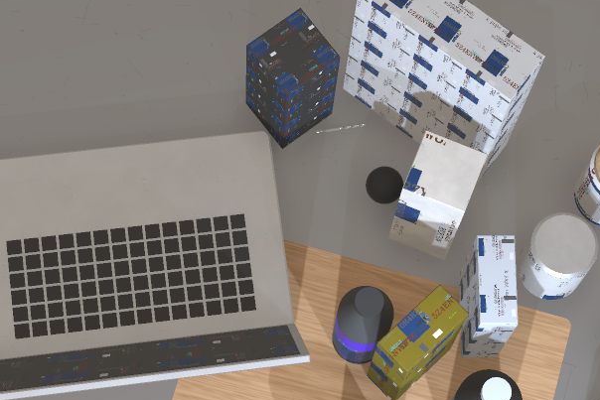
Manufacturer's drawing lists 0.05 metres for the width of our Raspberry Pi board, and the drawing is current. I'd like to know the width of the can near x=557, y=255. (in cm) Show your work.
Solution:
Depth ≈ 210.1 cm
Endpoints: (528, 238), (586, 273)
Size in the image = √((586 − 528)² + (273 − 238)²) = 68 px
Focal length ≈ 1950 px
Real size = depth × size in the image ÷ focal length = 210.1 × 68 ÷ 1950 = 7.3 cm
